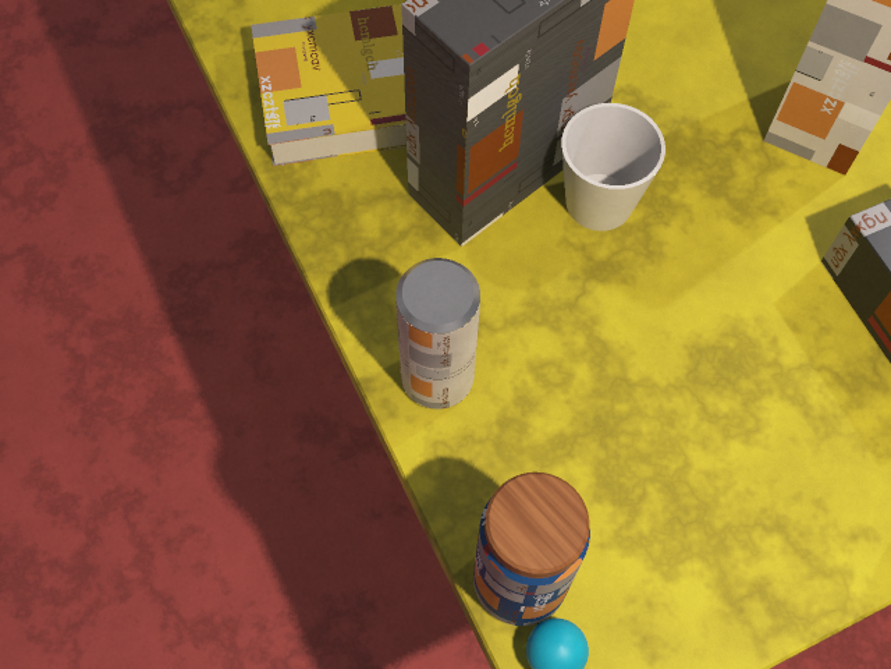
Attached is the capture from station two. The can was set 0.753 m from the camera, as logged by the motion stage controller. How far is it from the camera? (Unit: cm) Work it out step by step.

Depth = 75.3 cm (as stated)
So the depth is 75.3 cm.
